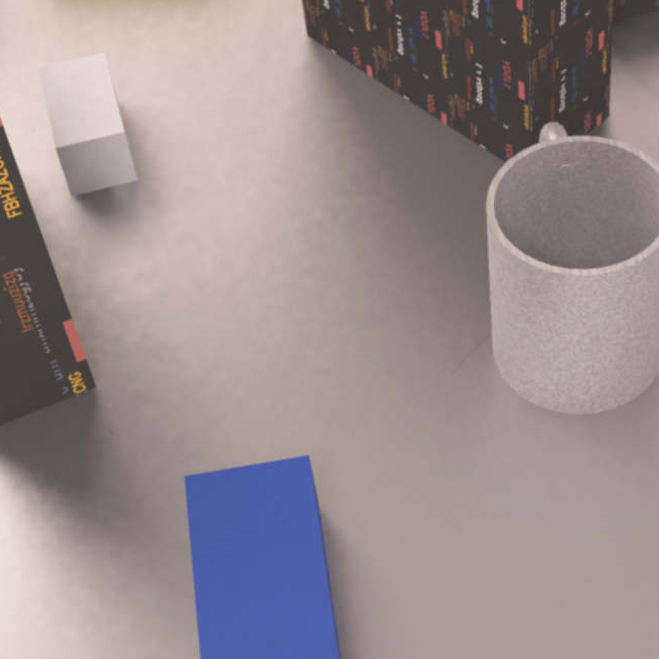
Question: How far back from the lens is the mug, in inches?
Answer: Depth: 26.5 in.

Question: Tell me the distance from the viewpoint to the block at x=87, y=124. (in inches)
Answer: Depth: 31.7 in.

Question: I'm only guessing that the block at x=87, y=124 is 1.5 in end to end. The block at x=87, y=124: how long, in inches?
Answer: I make the block at x=87, y=124 about 2.7 in.

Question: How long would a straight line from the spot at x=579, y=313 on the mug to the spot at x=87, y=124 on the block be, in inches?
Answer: I get 11 in.

